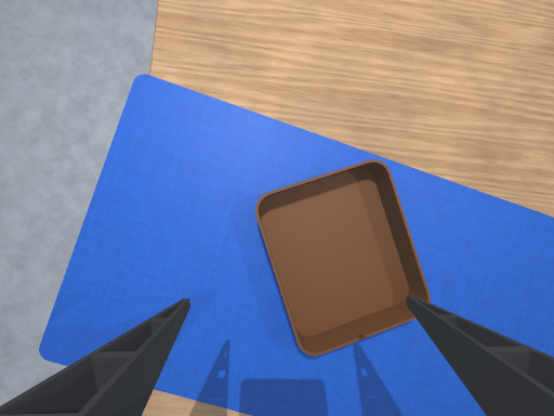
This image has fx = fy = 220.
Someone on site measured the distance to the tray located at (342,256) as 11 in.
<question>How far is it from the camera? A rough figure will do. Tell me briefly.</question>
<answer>11 in.</answer>
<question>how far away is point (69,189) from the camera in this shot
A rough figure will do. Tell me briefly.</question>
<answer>The camera is 41 in from point (69,189).</answer>
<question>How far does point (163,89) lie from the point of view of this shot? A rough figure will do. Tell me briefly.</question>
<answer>That's 11 in.</answer>
